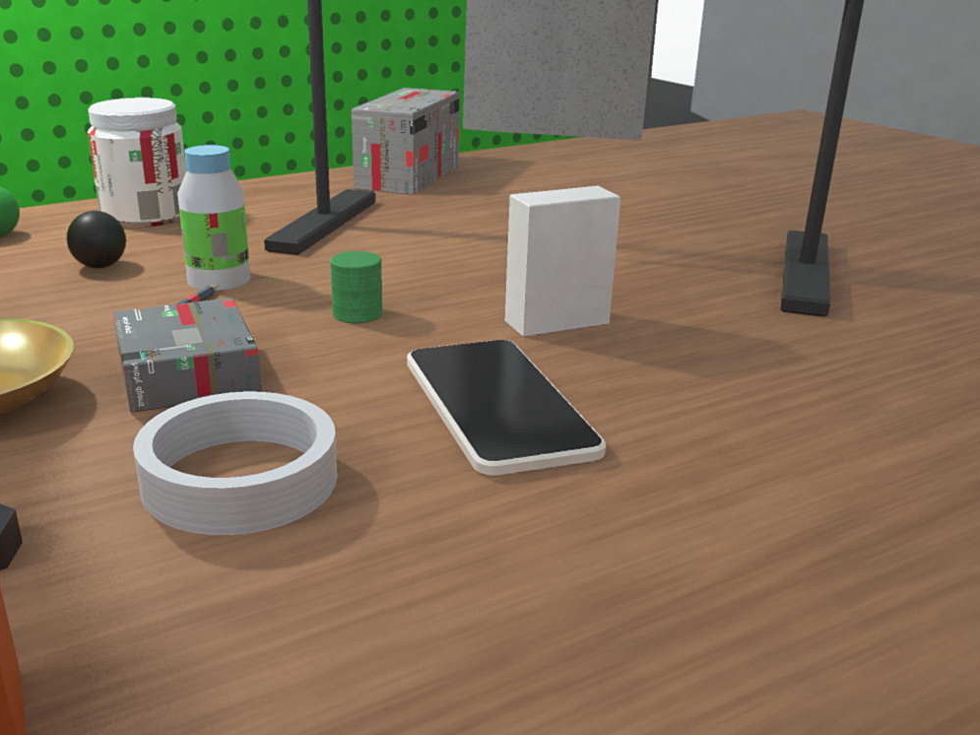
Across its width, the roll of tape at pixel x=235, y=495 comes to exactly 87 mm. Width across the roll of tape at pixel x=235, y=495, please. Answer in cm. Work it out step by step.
Physical span: about 8.7 cm (your figure)
There's nothing to calculate: the width is 8.7 cm.
